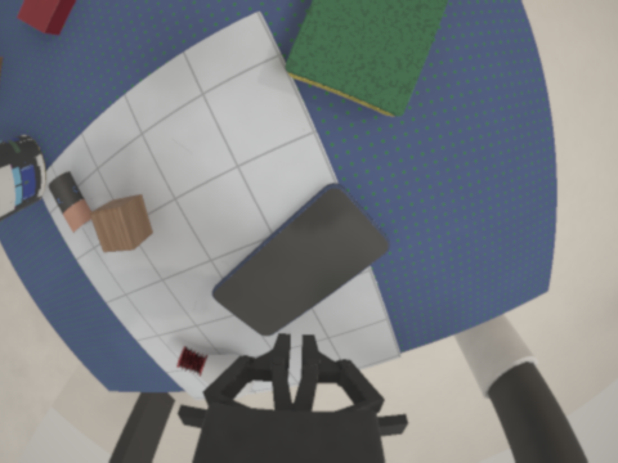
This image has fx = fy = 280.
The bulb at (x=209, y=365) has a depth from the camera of 24 cm.
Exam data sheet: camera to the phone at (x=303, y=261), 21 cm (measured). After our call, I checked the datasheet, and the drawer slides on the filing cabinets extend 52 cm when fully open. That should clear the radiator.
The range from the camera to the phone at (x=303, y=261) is 21 cm.
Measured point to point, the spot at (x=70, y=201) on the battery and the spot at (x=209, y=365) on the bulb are 20 cm apart.
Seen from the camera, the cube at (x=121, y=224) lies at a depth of 17 cm.
